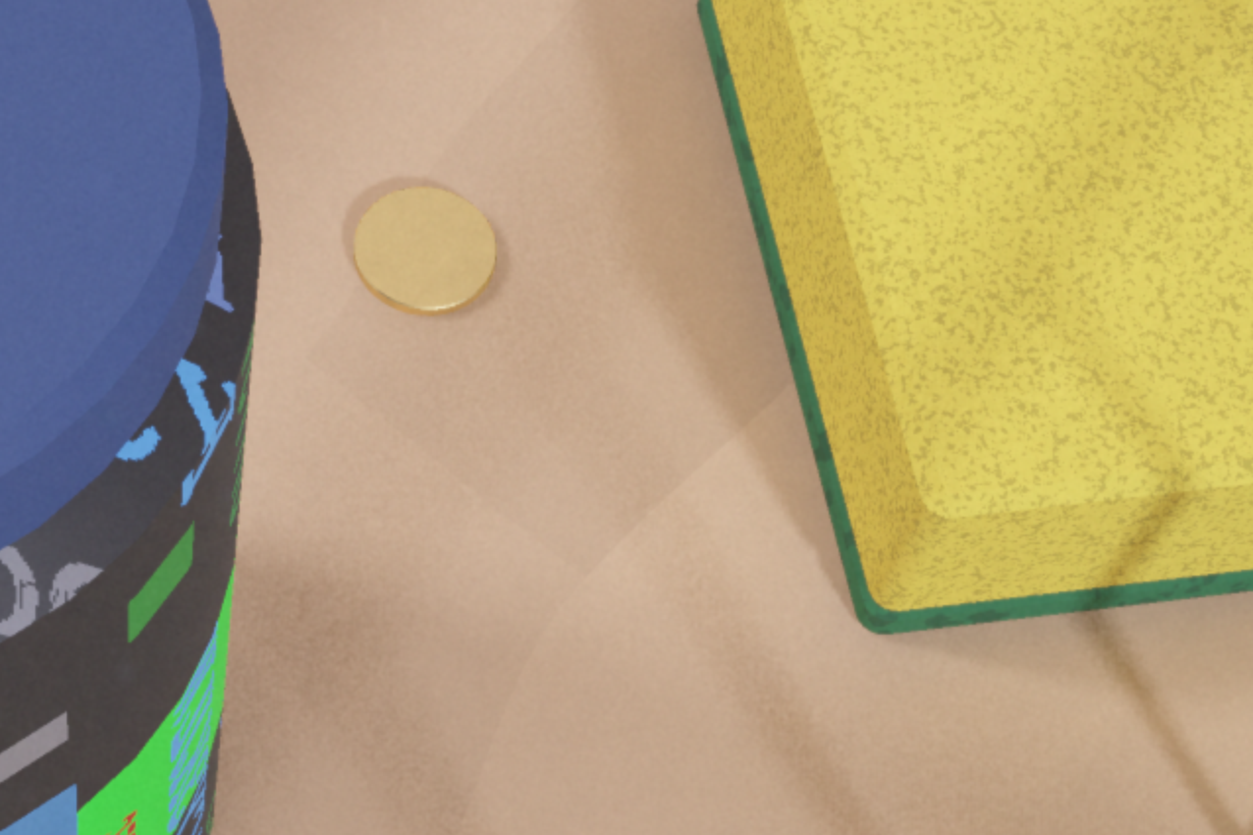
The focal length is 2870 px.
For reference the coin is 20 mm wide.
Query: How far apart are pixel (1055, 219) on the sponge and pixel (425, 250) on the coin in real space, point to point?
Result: 87 mm
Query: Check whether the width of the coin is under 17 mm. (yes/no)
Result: no
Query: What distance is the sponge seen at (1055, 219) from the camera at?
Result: 369 mm
